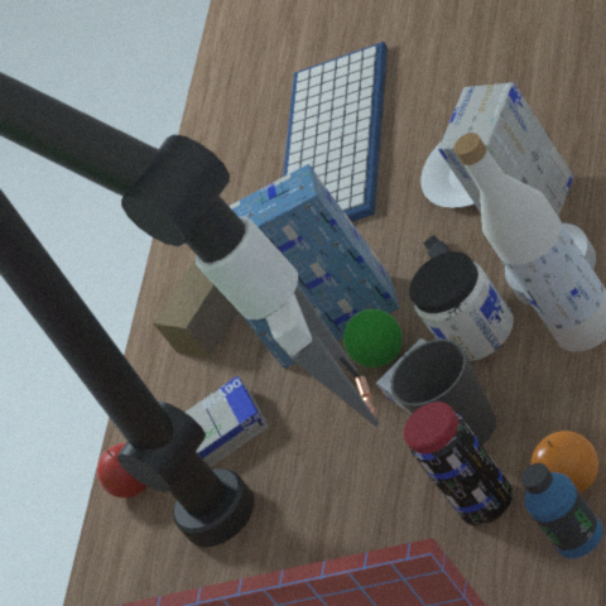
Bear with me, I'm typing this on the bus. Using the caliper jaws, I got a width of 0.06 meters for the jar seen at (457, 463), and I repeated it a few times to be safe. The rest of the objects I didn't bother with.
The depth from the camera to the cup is 3.04 meters.
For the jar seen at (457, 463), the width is 0.06 meters.
